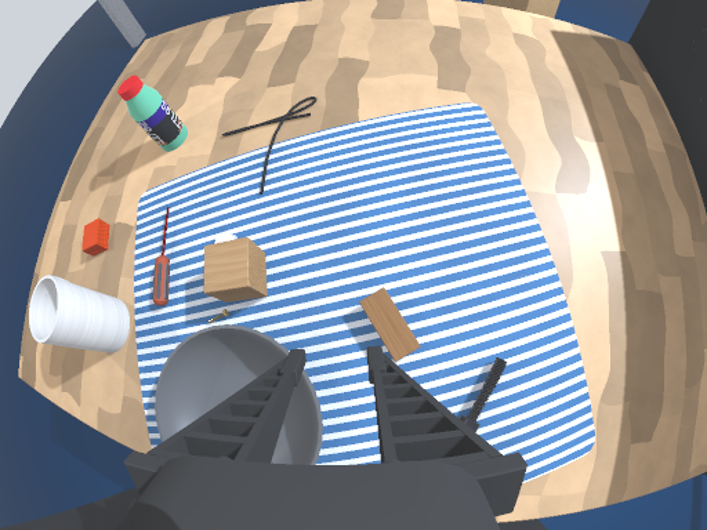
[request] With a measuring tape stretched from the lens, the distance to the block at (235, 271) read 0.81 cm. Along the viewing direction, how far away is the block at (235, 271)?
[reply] Roughly 26 cm. The 0.81 cm figure must have the wrong number or unit.
